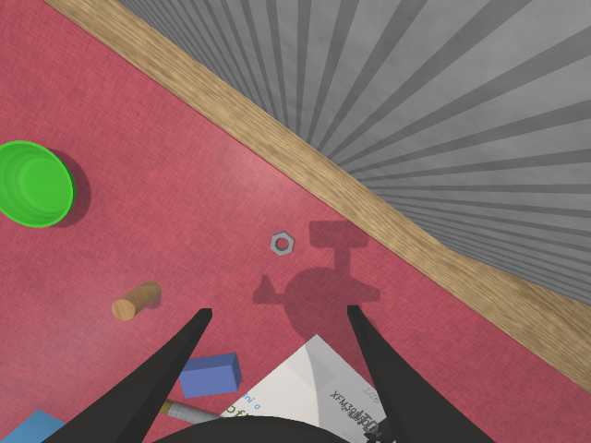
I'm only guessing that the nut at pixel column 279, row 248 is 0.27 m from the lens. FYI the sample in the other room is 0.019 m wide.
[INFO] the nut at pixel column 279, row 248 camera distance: 0.251 m
